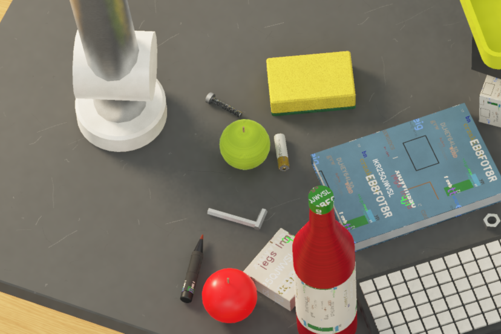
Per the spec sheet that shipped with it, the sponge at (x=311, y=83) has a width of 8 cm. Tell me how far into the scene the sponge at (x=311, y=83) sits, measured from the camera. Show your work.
Physical size ≈ 8.0 cm (from the question)
Opposite edges: (308, 54), (313, 112)
Size in the image = √((313 − 308)² + (112 − 54)²) = 58 px
Focal length ≈ 3240 px
Depth = focal length × physical size / size in the image = 3240 × 8.0 / 58 = 446.9 cm
